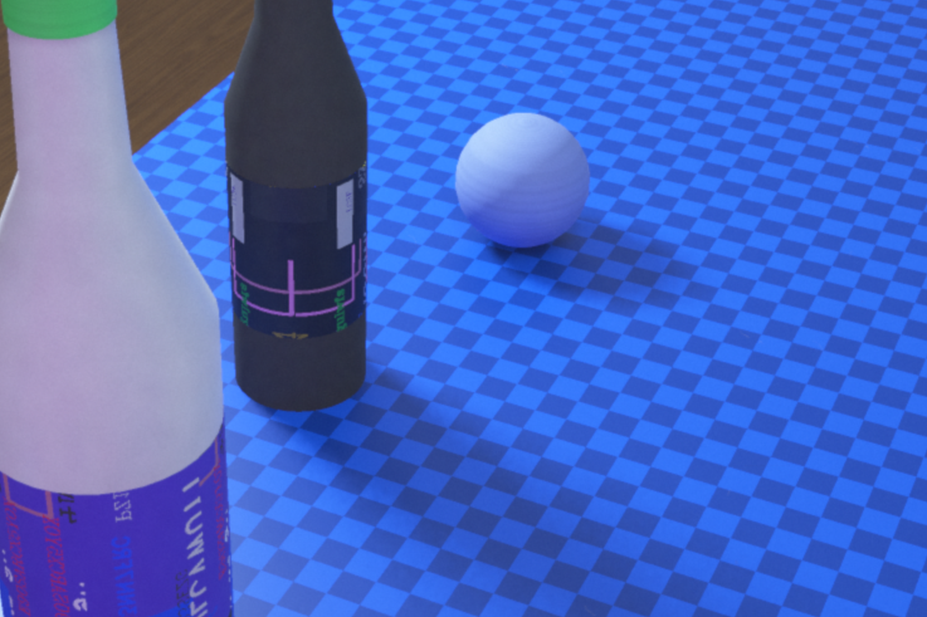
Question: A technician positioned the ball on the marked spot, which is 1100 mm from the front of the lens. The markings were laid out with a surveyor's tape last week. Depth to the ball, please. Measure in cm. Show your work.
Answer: Depth = 110.0 cm (your figure)
Answer: 110.0 cm
